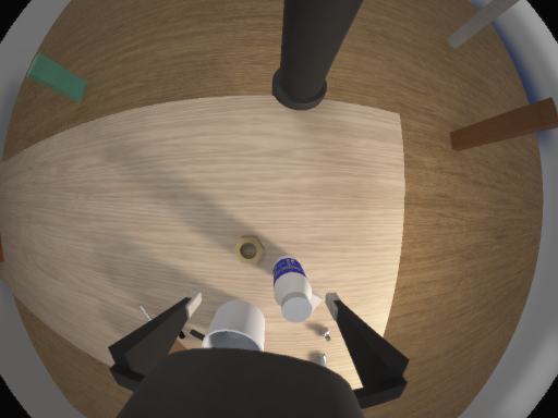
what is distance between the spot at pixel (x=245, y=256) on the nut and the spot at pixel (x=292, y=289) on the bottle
116 mm

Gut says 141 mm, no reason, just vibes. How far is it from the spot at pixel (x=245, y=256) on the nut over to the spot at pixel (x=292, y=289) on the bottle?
116 mm

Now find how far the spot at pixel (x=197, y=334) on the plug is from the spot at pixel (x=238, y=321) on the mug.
132 mm

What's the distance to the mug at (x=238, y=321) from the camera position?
243 mm

